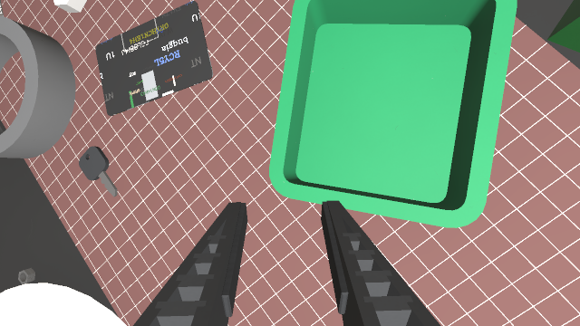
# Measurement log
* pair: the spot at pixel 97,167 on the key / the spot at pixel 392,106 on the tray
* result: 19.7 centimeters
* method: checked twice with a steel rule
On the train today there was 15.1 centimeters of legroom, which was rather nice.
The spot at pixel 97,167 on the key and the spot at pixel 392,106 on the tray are 19.7 centimeters apart.
